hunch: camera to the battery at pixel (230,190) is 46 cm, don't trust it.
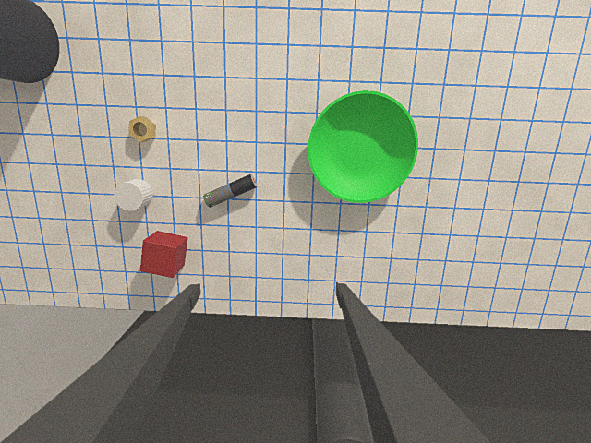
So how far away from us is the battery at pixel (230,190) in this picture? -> 39.4 cm
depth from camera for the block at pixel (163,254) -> 39.4 cm
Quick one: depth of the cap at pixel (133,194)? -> 38.9 cm
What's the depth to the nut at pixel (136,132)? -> 38.8 cm
